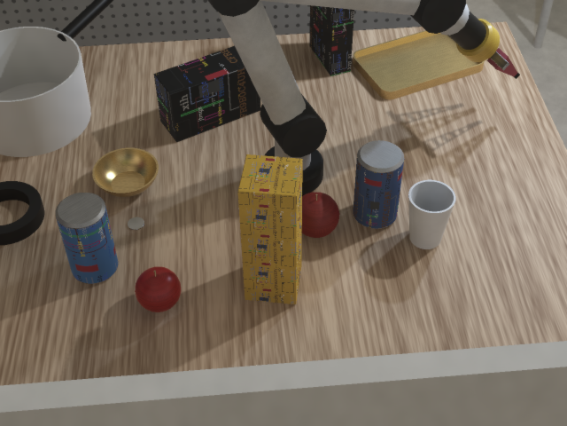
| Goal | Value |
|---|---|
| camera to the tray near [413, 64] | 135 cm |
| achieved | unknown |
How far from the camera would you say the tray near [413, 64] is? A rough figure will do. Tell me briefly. Somewhere near 154 cm.
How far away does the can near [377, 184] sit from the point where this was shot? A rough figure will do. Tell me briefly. Roughly 120 cm from the viewpoint.
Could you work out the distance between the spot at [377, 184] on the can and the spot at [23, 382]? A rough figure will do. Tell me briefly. Roughly 54 cm in a straight line.
